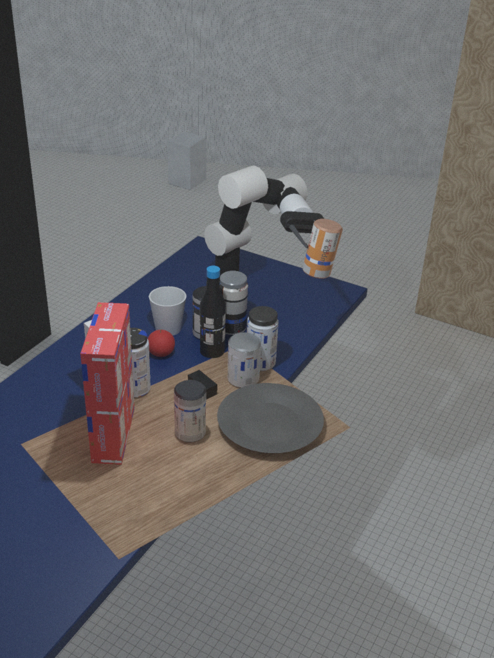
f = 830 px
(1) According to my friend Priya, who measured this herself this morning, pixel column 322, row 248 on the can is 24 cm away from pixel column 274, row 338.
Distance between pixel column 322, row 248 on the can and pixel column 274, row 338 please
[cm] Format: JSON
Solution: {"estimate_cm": 24}
